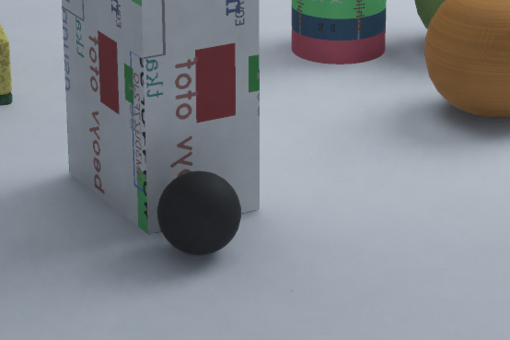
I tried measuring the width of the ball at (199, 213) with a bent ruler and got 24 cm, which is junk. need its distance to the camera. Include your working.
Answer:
True size ≈ 3.9 cm
Edges: (157, 212), (240, 212)
Size in pixels = 240 - 157 = 83 px
Focal length ≈ 1960 px
Depth = focal length * true size / size in pixels = 1960 * 3.9 / 83 = 92.1 cm
